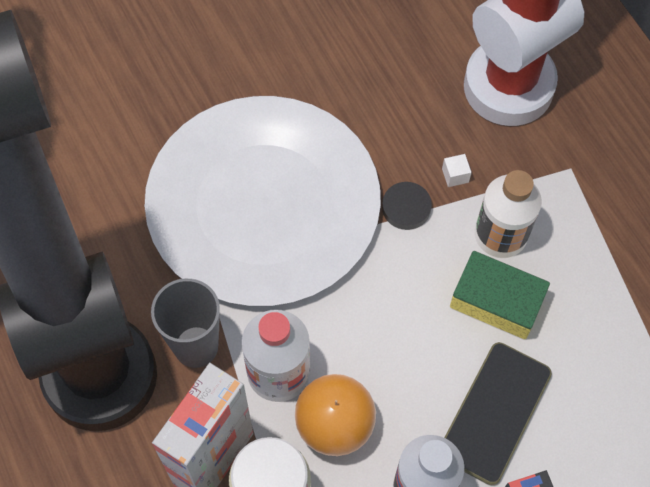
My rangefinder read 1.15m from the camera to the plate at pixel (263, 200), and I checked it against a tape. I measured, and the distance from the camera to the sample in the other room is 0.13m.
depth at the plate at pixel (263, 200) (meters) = 1.15
